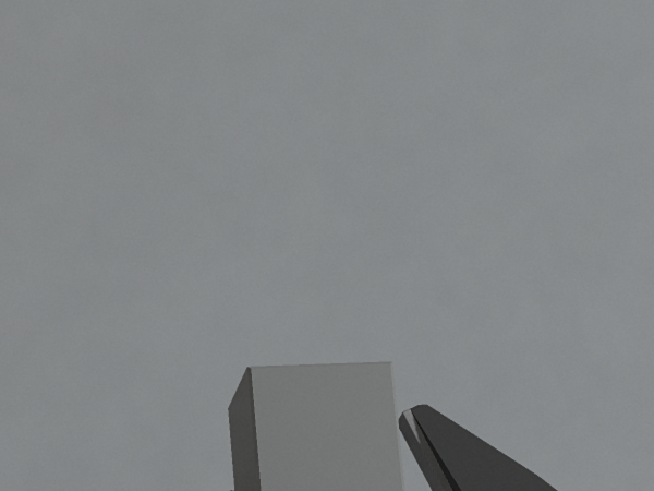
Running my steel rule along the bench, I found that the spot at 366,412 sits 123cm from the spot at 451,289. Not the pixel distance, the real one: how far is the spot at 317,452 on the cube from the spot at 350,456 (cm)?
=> 0.8cm
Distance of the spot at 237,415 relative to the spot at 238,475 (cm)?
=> It comes to 1.5cm.
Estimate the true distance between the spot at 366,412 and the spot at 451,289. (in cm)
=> 123cm, going by the figure you gave.
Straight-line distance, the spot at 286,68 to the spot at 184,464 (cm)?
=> Straight line: 23.9cm.
